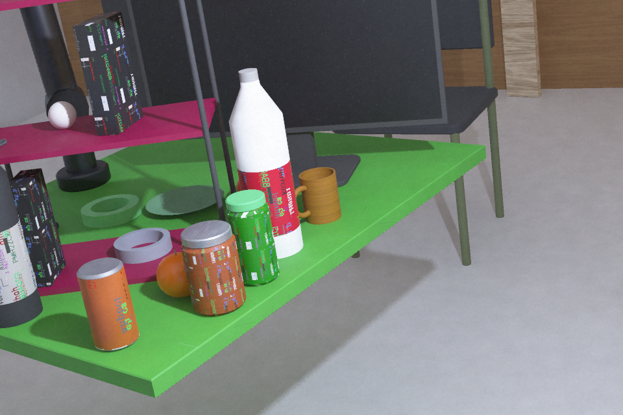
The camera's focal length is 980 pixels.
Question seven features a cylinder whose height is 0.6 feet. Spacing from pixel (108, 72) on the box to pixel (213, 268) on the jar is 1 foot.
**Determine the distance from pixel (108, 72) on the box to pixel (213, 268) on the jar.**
No need to estimate: it's 1 foot.

